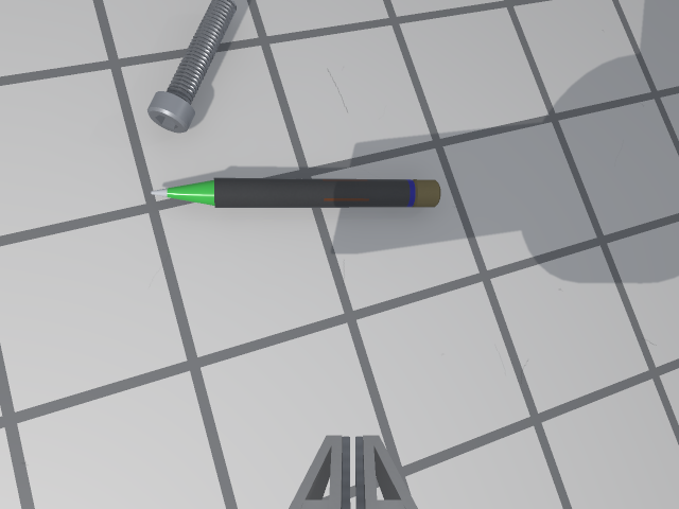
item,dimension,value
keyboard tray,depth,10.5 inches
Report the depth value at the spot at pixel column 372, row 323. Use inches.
8.2
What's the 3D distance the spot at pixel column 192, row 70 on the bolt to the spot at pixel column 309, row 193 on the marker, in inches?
2.5
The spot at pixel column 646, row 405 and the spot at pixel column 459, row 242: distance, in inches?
4
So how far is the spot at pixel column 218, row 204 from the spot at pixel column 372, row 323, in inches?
2.9
